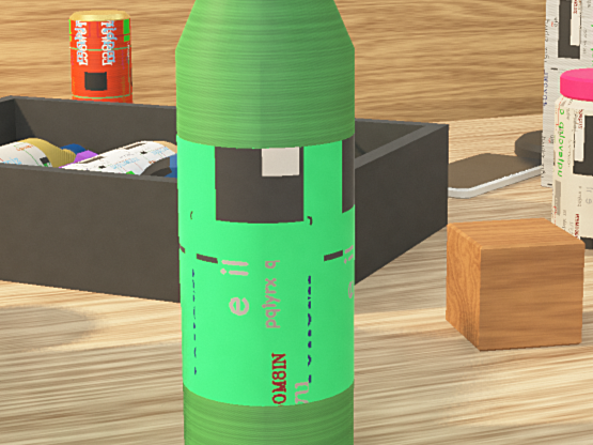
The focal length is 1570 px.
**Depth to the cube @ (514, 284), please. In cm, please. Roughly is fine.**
Approx. 86 cm.

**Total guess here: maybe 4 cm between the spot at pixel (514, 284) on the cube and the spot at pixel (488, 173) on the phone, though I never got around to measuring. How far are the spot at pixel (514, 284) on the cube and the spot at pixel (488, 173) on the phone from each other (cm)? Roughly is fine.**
Approx. 45 cm.

